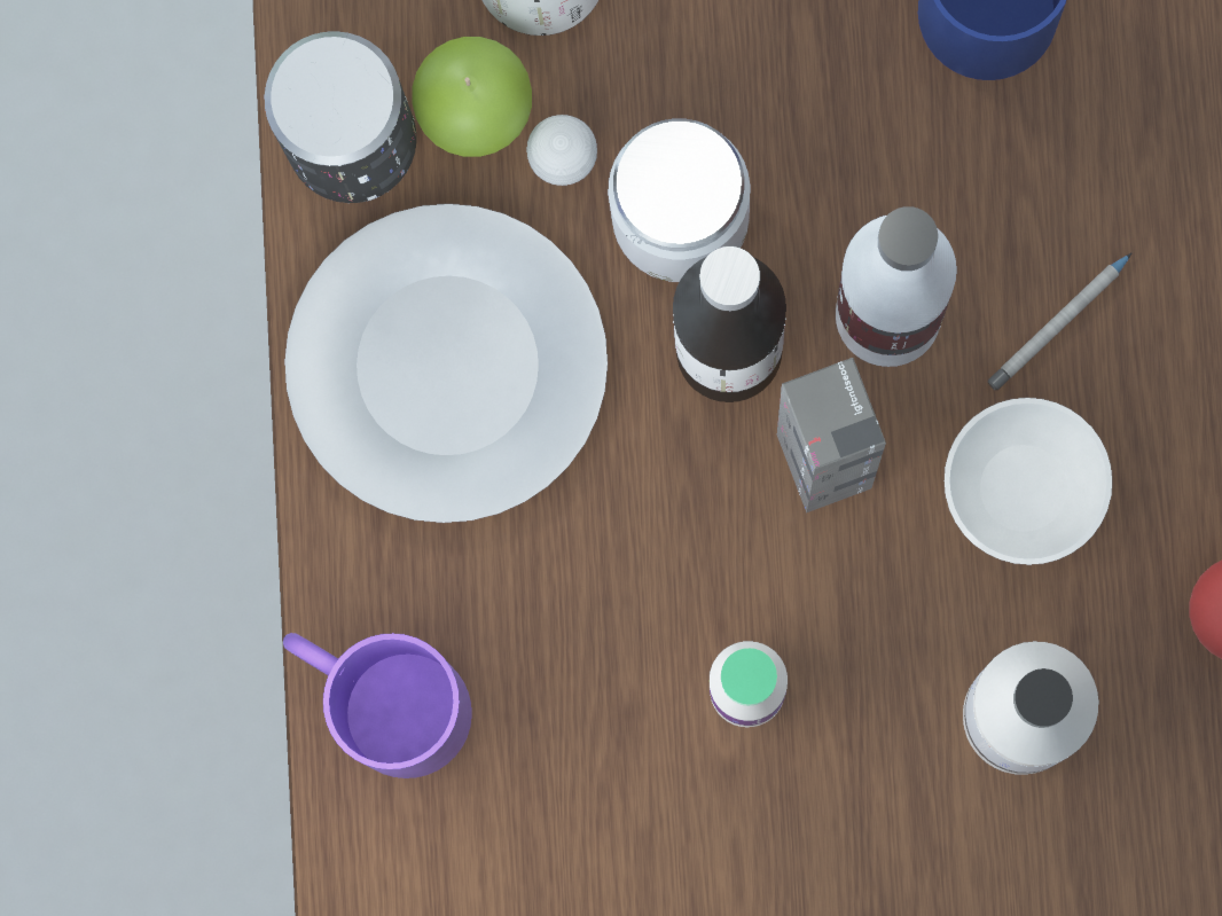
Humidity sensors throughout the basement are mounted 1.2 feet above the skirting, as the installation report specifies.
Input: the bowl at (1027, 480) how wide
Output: 0.3 feet
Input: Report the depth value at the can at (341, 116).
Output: 6.6 feet
